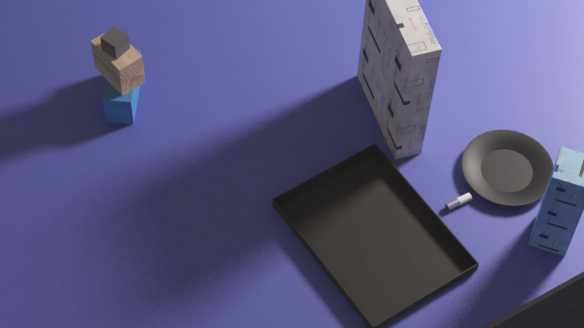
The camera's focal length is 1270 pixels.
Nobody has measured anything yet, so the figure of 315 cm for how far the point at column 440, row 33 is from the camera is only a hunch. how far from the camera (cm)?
252
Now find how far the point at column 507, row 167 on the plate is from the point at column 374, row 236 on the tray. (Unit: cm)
29
